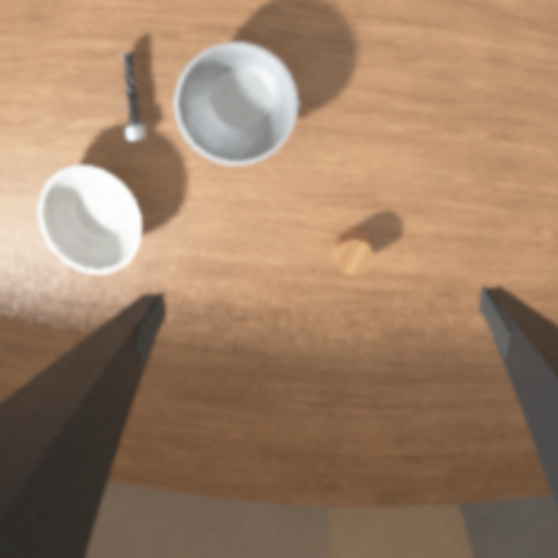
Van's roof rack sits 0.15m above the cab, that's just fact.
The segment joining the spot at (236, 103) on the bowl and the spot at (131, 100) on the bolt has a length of 0.09m.
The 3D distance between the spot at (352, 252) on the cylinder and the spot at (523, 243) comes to 0.18m.
